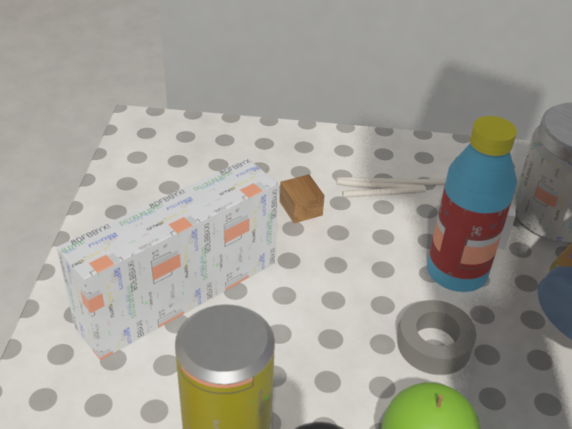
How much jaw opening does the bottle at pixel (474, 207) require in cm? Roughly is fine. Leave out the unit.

5

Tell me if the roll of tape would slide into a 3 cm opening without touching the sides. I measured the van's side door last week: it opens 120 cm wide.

No

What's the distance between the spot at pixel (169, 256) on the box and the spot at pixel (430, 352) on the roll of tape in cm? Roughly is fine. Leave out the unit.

20

